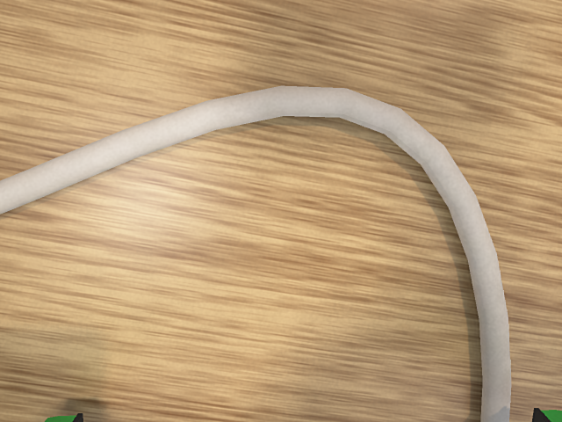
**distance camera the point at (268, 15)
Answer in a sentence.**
The depth is 108 mm.

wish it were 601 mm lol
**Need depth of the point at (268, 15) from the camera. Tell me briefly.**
Depth: 108 mm.

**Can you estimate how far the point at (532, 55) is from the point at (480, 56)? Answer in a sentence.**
They're about 13 mm apart.

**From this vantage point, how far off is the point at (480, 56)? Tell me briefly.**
Looks like 114 mm.

